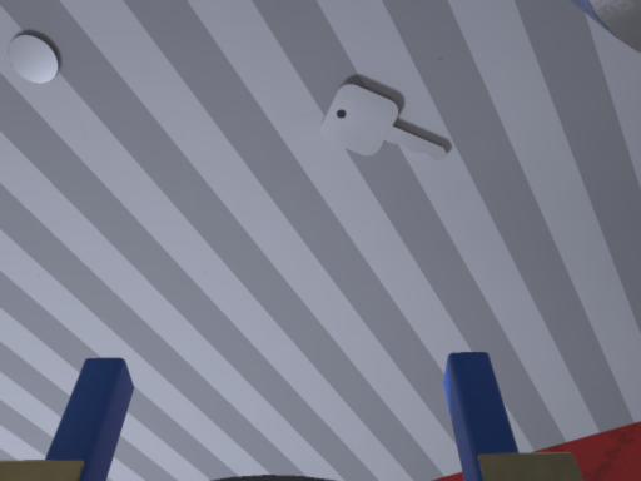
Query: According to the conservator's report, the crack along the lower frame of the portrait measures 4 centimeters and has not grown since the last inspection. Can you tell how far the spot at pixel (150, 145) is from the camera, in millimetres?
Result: The range from the camera to the spot at pixel (150, 145) is 248 mm.
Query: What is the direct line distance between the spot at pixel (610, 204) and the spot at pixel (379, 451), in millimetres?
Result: In the real scene, the spot at pixel (610, 204) and the spot at pixel (379, 451) are separated by 212 mm, point to point.
